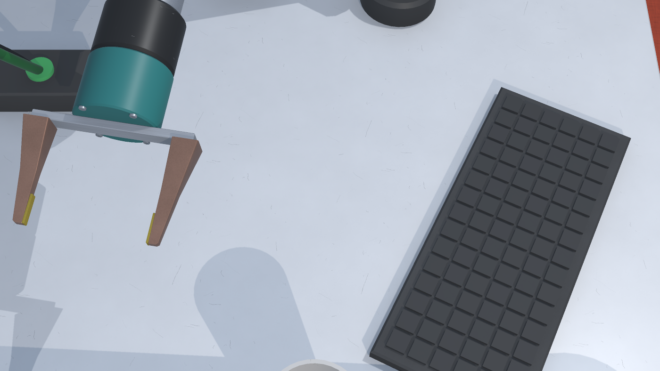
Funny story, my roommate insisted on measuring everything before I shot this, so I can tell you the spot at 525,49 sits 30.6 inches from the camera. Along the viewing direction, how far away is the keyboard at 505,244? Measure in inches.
26 inches

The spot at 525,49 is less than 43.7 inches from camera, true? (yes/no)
Yes

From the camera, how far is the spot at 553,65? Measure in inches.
30.3 inches

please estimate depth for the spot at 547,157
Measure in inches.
27.6 inches

